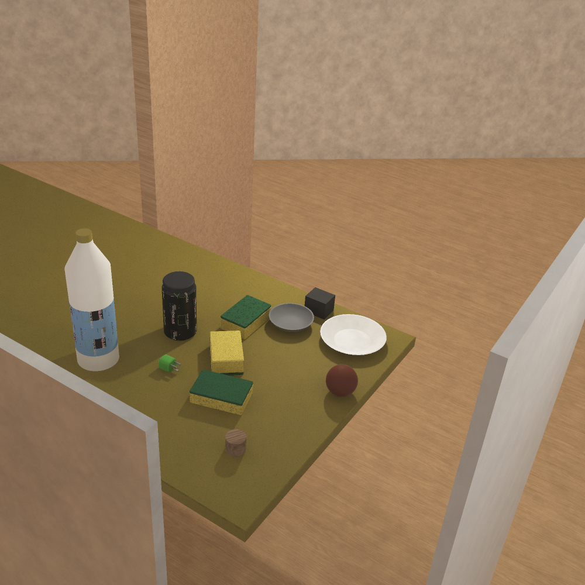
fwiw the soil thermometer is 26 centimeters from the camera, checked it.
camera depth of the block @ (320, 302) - 171 centimeters
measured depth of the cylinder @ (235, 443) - 134 centimeters
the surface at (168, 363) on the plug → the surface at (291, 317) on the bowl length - 34 centimeters
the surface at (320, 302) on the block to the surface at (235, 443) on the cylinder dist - 48 centimeters
